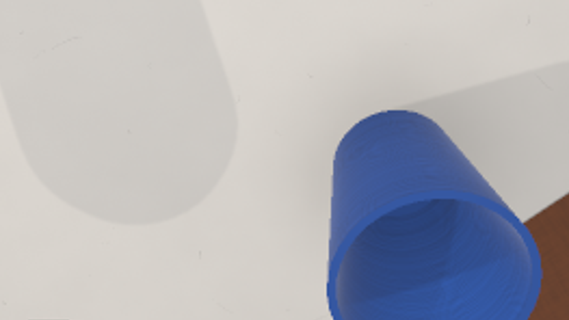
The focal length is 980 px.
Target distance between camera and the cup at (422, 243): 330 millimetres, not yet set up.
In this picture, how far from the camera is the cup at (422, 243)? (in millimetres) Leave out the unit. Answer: 386
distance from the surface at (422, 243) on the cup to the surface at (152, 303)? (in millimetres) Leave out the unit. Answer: 118
